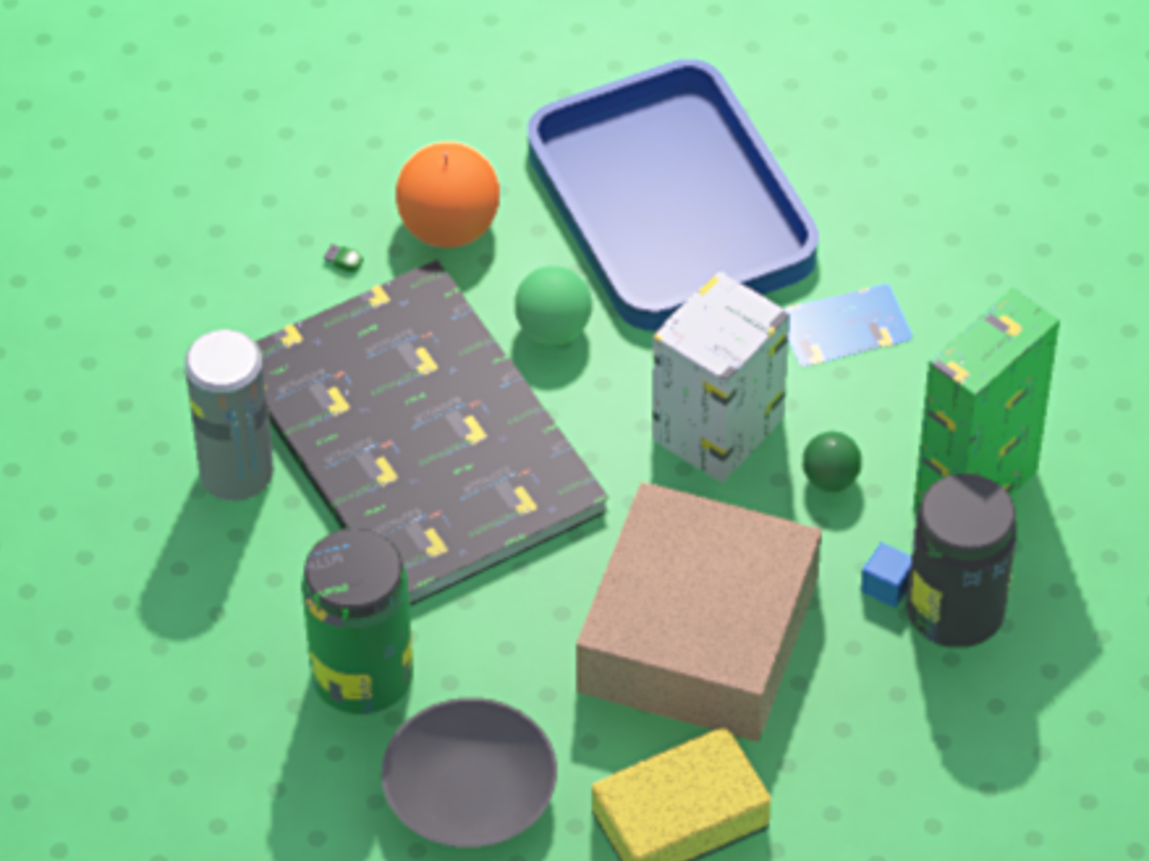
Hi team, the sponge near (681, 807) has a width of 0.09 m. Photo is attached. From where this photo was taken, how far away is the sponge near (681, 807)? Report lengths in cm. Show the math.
Real size ≈ 9.0 cm (from the question)
Endpoints: (660, 757), (703, 856)
Size in the image = sqrt((703 - 660)^2 + (856 - 757)^2) = 108 px
Focal length ≈ 4070 px
Distance = focal length * real size / size in the image = 4070 * 9.0 / 108 = 339.2 cm
